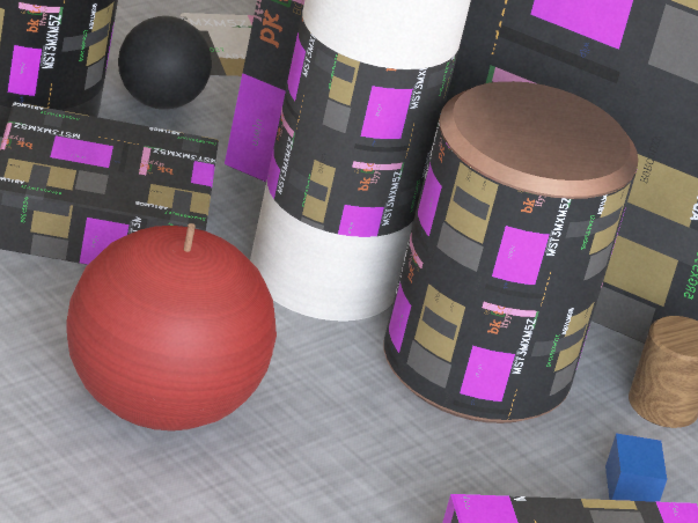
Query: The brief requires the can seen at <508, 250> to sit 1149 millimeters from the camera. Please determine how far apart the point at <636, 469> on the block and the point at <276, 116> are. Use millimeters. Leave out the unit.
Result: 225
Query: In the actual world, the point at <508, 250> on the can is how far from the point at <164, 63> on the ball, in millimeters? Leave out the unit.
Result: 223
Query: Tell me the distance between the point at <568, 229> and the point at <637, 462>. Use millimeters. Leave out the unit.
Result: 91
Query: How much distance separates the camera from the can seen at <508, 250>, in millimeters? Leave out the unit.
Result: 904
